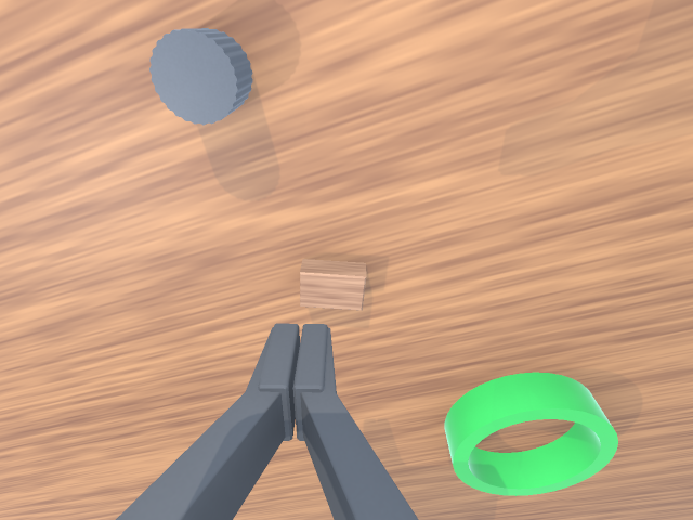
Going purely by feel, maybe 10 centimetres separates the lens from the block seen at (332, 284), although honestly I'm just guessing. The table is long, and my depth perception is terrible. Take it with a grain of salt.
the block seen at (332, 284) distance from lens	16 centimetres
